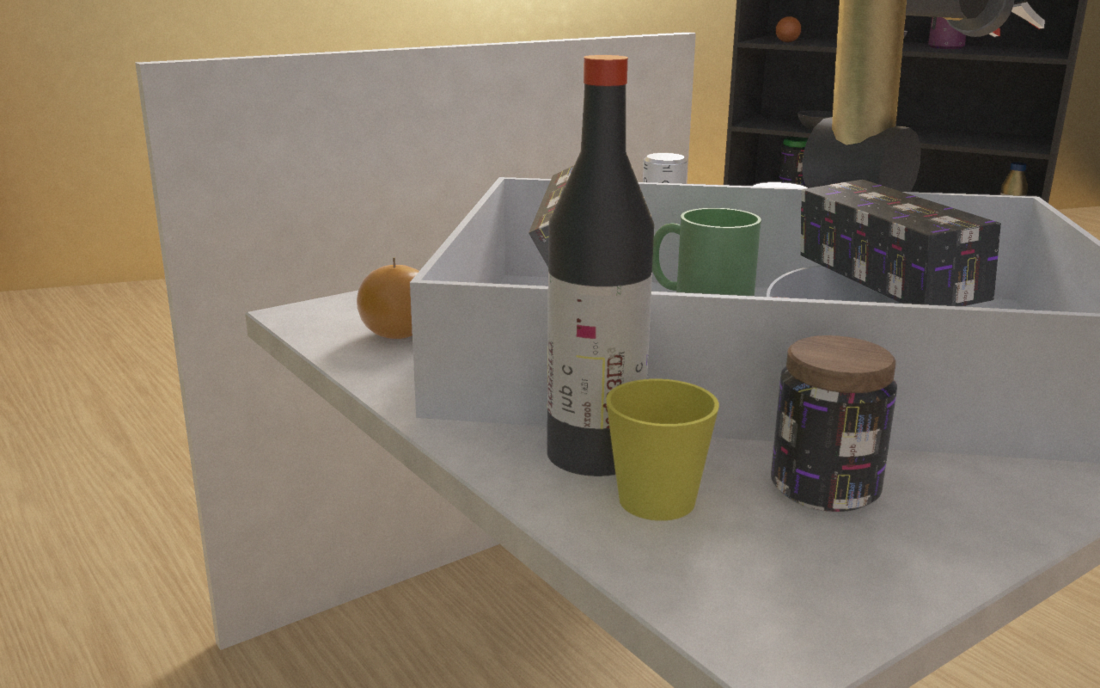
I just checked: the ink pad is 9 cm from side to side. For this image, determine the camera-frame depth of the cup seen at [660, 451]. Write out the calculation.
Physical span ≈ 6.5 cm
Opposite edges: (611, 437), (704, 460)
Apparent span = √((704 - 611)² + (460 - 437)²) = 96 px
Focal length ≈ 1010 px
Distance from the camera = focal length · physical span / apparent span = 1010 · 6.5 / 96 = 68.4 cm
